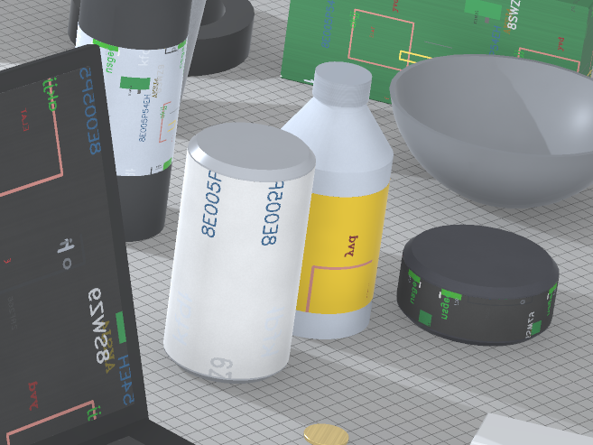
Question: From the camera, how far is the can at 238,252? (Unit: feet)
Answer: 7.3

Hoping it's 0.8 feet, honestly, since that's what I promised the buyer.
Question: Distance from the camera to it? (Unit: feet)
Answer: 7.3

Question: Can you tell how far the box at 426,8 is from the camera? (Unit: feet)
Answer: 8.5

